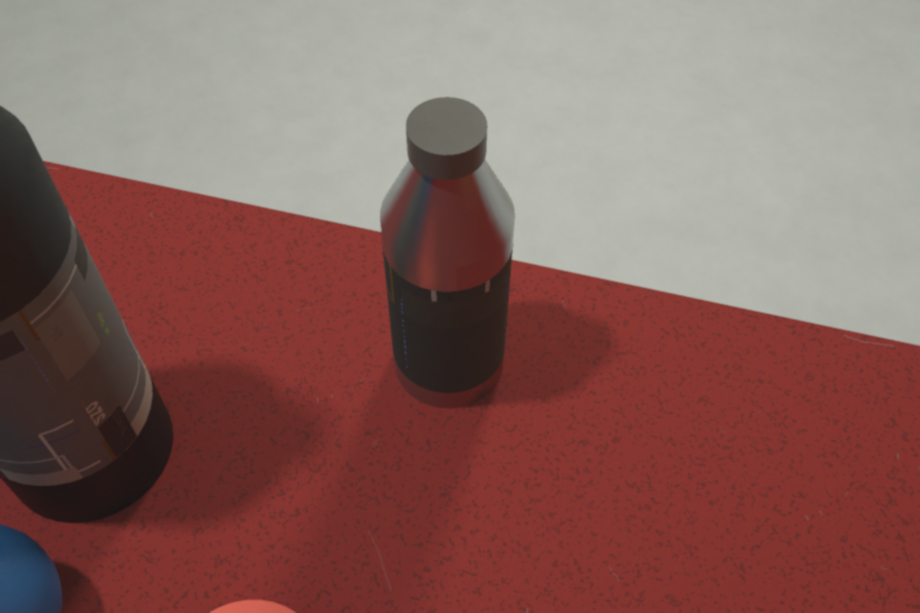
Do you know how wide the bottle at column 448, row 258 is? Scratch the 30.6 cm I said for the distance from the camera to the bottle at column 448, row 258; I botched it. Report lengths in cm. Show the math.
Depth ≈ 39.2 cm
Endpoints: (383, 252), (512, 252)
Span in pixels = 512 - 383 = 129 px
Focal length ≈ 960 px
True span = depth * span in pixels / focal length = 39.2 * 129 / 960 = 5.3 cm
